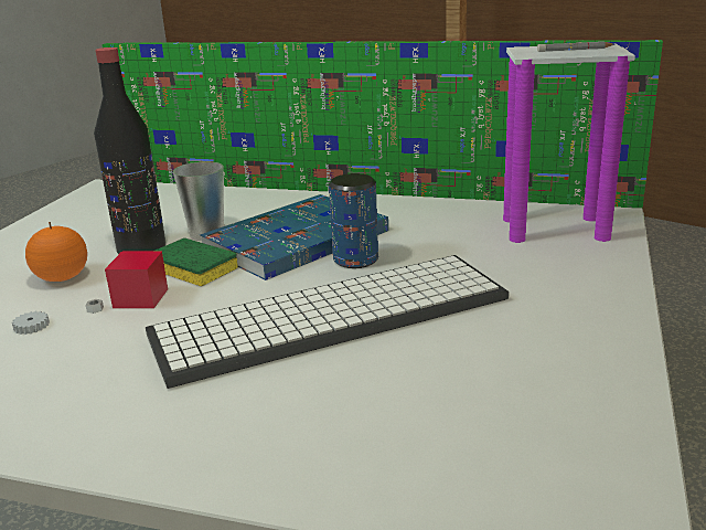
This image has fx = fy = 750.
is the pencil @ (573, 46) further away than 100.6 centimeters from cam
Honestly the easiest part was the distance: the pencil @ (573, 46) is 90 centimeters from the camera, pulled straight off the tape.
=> No.
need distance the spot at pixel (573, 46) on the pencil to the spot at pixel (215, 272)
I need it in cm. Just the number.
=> 50.8
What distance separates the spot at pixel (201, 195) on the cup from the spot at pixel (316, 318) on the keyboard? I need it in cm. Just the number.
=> 30.4
